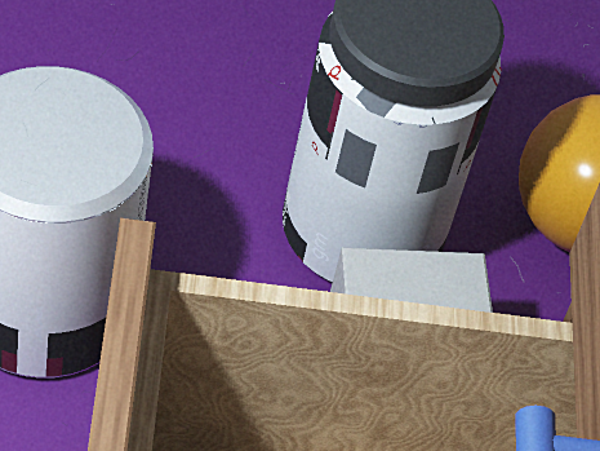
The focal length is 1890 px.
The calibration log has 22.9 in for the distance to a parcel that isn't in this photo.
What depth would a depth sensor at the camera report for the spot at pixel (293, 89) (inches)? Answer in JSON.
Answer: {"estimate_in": 34.3}
